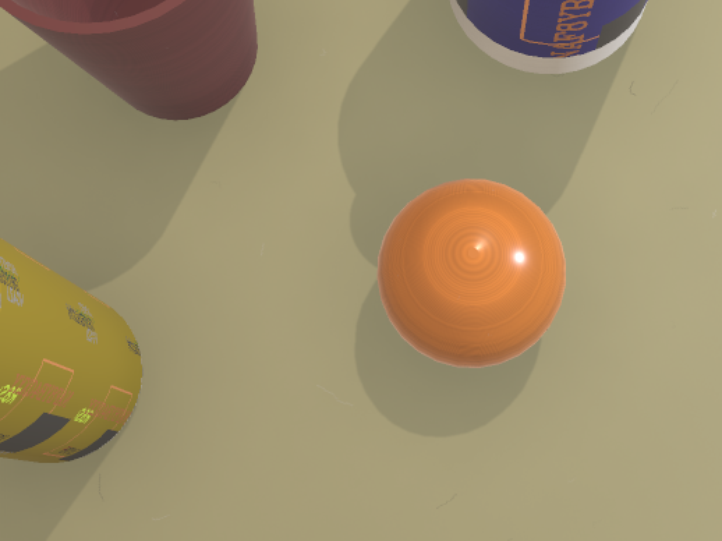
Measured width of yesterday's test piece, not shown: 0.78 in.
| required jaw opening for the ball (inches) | 2.1 |
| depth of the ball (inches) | 13.3 |
